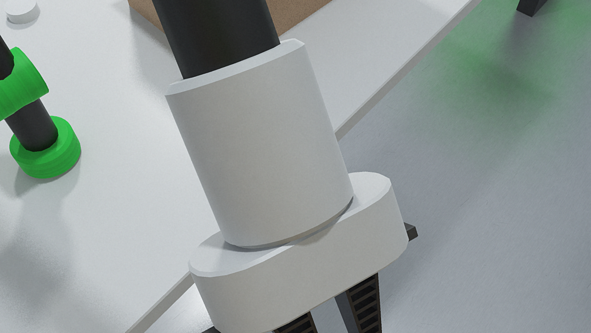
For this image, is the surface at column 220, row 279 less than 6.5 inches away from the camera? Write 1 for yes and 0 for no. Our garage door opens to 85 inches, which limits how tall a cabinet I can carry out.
0.
